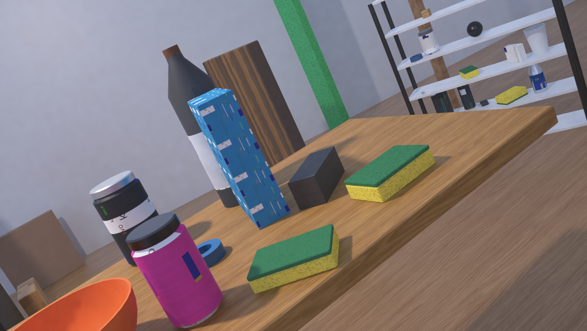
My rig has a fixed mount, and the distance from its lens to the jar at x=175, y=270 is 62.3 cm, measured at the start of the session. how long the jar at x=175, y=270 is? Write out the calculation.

Depth ≈ 62.3 cm (given)
Endpoints: (146, 220), (204, 320)
Span in pixels = √((204 - 146)² + (320 - 220)²) = 116 px
Focal length ≈ 520 px
Actual span = depth × span in pixels / focal length = 62.3 × 116 / 520 = 13.9 cm
